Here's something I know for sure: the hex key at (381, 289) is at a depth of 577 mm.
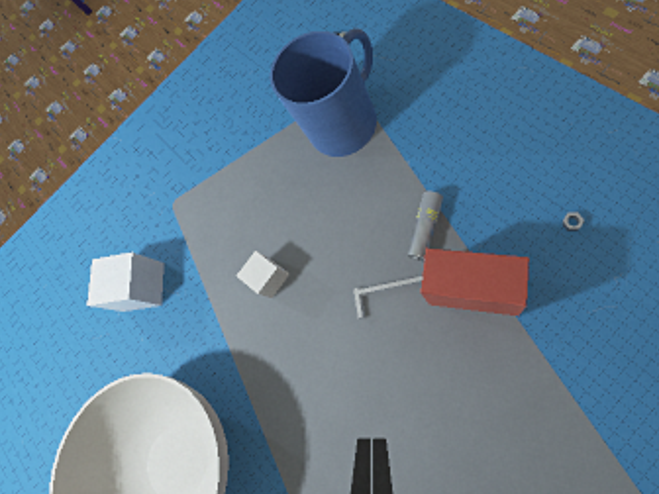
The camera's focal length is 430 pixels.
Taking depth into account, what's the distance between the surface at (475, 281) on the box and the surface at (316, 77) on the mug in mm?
387 mm
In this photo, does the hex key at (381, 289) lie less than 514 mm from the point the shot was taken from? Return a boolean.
false
